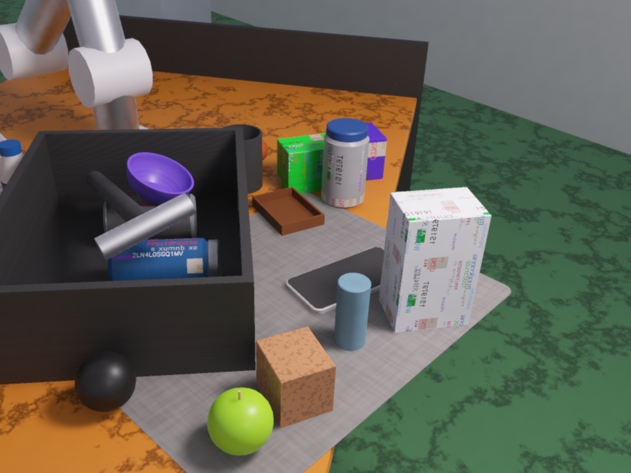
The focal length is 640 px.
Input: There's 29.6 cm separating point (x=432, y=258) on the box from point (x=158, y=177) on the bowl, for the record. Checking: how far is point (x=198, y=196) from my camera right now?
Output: 73.9 cm.
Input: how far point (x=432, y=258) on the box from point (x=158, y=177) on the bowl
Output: 29.6 cm.
